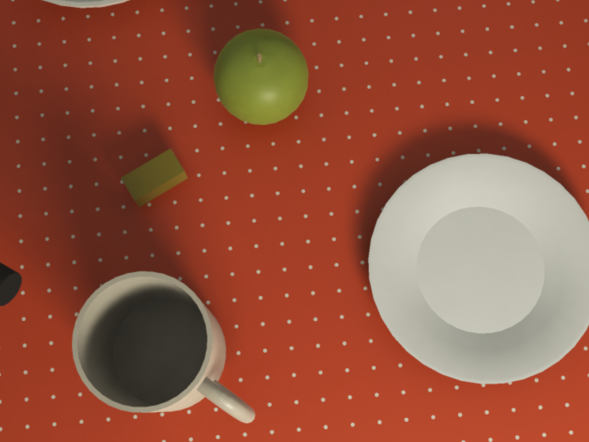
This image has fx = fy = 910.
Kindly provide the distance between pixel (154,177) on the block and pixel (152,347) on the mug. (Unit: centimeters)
~11.9 centimeters
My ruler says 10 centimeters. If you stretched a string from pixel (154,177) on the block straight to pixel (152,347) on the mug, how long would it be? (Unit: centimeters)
10 centimeters
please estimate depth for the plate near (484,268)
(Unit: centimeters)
~54.3 centimeters
